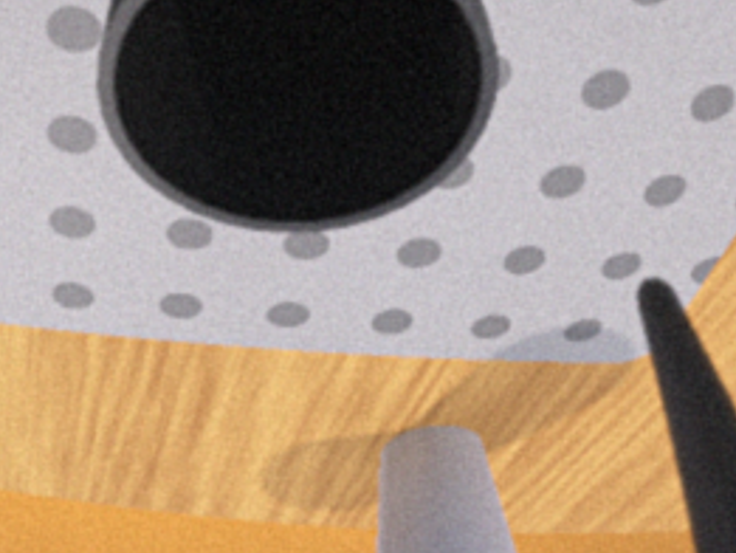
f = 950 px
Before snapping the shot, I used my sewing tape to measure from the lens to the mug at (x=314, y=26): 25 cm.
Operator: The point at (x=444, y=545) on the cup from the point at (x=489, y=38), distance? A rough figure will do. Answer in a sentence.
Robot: I get 30 cm.
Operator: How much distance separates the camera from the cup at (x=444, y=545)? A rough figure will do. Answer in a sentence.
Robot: It's 42 cm away.
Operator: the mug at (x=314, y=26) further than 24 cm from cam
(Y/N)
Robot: Y.
